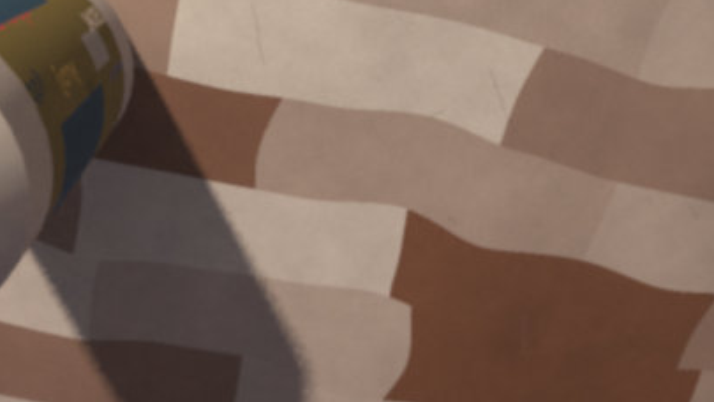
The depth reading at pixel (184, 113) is 24 cm.
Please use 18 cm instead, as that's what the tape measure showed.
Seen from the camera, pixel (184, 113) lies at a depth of 18 cm.
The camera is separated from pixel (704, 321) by 21.7 cm.
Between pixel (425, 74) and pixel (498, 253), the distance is 5.3 cm.
